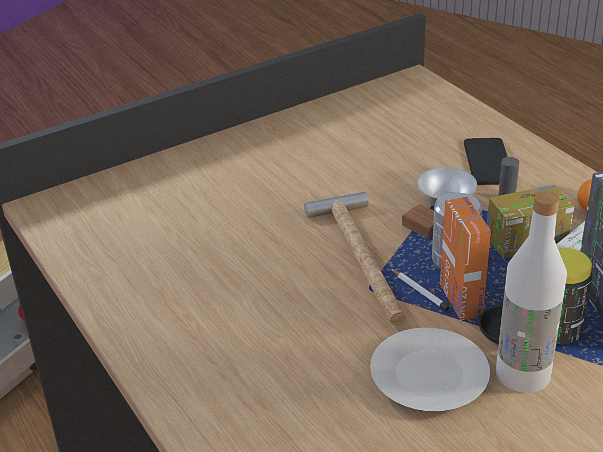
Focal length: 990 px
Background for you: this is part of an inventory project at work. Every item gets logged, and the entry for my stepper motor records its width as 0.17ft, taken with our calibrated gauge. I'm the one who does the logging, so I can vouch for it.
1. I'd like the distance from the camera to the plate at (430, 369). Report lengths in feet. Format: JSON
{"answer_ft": 4.6}
